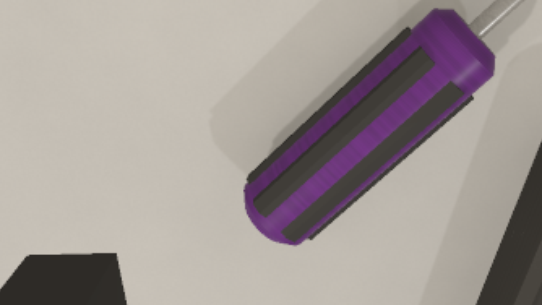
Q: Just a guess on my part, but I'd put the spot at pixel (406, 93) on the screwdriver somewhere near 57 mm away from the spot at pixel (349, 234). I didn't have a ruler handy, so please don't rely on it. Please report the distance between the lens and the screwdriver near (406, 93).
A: 142 mm
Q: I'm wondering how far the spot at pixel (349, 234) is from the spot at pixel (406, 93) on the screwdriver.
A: 54 mm
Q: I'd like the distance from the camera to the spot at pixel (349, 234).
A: 182 mm
